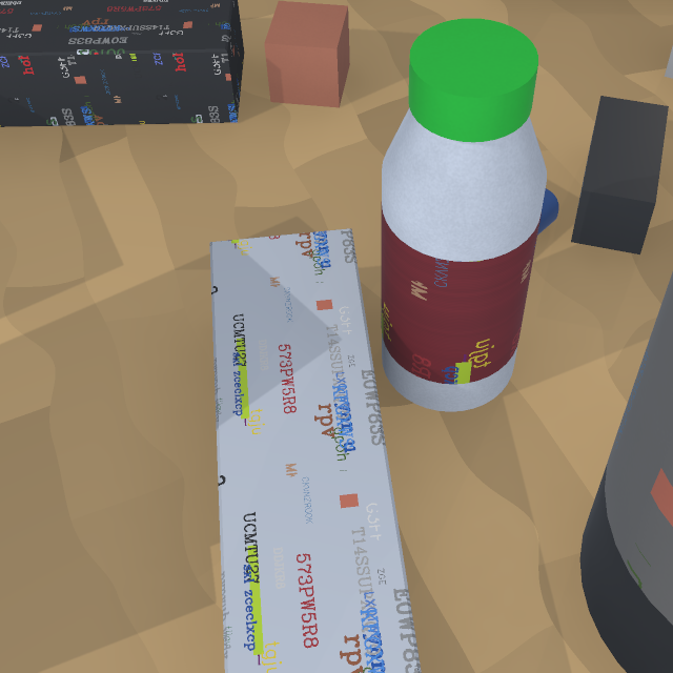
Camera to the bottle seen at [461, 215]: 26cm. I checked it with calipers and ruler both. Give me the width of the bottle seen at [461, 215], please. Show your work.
Depth ≈ 26.0 cm (from the question)
Endpoints: (382, 215), (541, 215)
Apparent size = 541 - 382 = 159 px
Focal length ≈ 1000 px
Real size = depth * apparent size / focal length = 26.0 * 159 / 1000 = 4.1 cm
